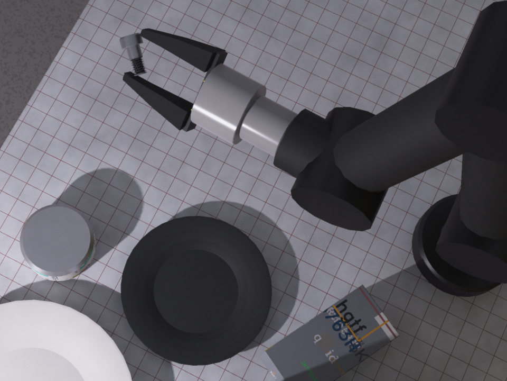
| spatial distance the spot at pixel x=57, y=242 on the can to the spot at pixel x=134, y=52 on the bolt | 232 millimetres |
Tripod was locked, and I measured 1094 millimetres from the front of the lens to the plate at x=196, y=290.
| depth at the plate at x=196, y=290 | 1094 millimetres |
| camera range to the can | 1078 millimetres |
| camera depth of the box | 1025 millimetres |
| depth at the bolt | 1039 millimetres |
